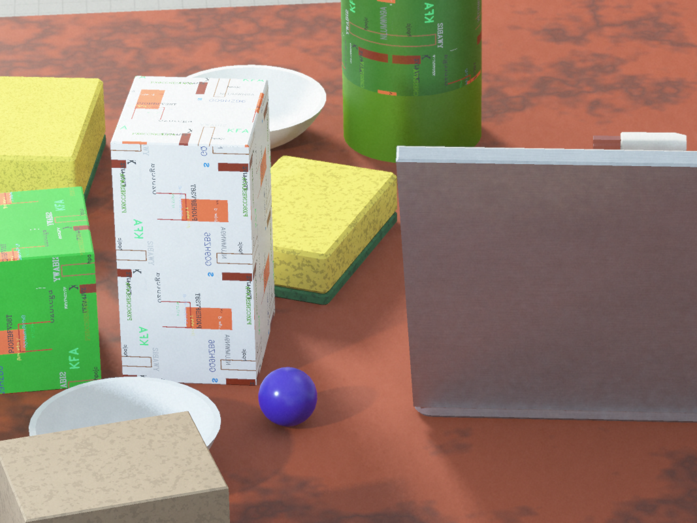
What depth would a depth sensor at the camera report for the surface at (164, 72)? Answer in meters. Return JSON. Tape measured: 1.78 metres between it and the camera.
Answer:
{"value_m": 1.78}
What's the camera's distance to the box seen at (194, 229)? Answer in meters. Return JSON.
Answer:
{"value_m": 1.46}
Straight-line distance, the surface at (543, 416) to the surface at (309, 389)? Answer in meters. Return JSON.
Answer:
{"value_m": 0.1}
